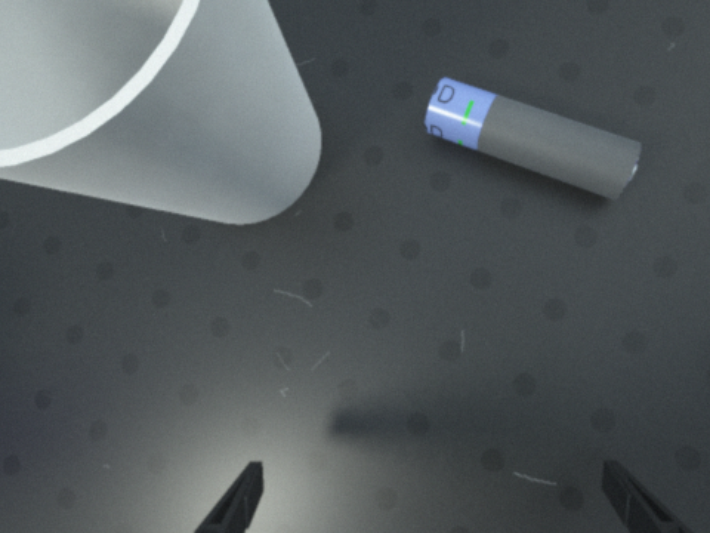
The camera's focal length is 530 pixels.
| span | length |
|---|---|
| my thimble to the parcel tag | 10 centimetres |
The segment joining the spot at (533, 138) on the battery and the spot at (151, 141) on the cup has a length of 11 centimetres.
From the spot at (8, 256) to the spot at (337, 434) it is 15 centimetres.
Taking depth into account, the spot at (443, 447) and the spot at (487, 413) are 2 centimetres apart.
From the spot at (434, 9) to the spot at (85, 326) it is 17 centimetres.
